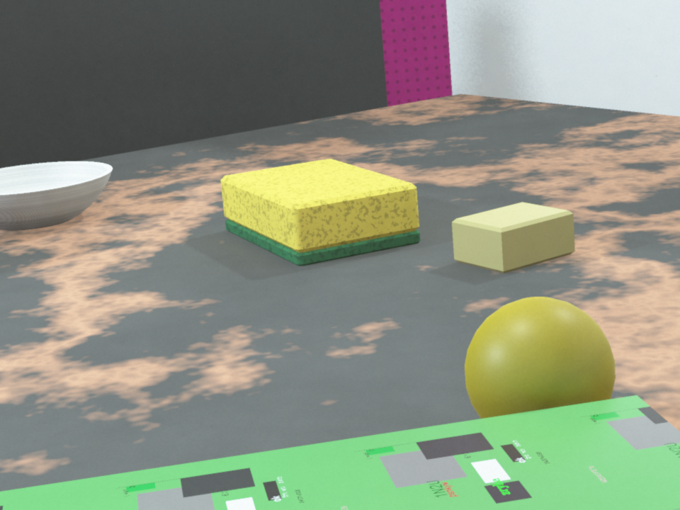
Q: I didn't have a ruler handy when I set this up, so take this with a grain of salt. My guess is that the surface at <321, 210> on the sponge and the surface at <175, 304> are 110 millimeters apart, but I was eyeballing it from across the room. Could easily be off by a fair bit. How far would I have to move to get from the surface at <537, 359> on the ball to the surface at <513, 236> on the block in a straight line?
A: 209 millimeters
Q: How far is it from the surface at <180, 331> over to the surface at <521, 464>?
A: 231 millimeters
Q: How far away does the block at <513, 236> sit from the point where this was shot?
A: 573 millimeters
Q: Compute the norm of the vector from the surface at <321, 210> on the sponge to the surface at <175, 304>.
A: 84 millimeters
